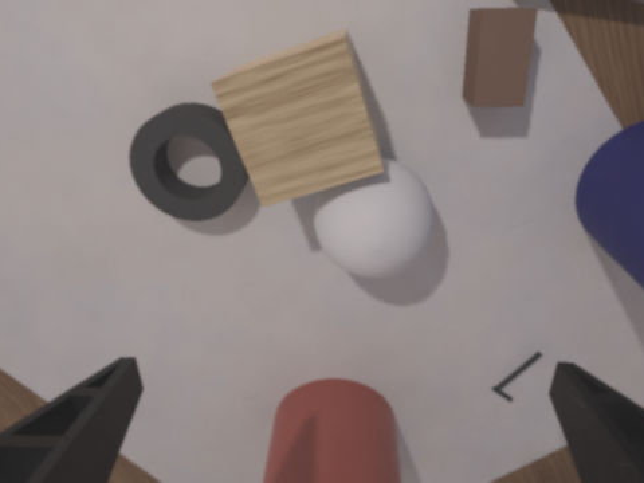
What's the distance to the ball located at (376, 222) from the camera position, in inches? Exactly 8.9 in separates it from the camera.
8.9 in.
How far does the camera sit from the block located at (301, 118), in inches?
About 8.2 in.
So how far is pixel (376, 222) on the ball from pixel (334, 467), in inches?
About 6 in.
